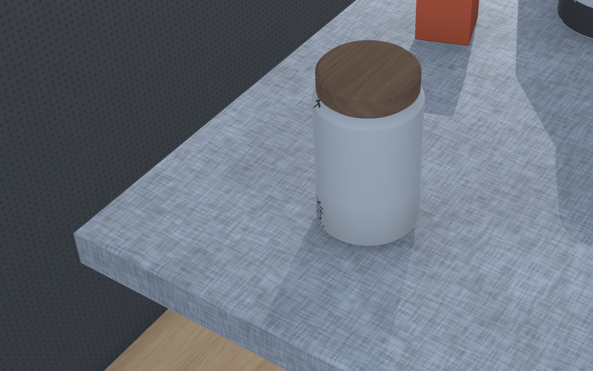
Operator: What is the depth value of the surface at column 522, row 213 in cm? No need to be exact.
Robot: About 64 cm.
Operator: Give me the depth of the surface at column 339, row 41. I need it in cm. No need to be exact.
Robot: About 80 cm.
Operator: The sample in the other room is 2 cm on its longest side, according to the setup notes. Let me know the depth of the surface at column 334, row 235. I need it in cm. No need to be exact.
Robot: About 62 cm.
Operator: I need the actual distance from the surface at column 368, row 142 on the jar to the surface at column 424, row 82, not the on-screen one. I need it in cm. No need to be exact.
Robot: About 20 cm.
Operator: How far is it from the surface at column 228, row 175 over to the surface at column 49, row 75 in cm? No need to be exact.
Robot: About 48 cm.
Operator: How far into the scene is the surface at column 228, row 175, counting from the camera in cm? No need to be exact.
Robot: About 68 cm.
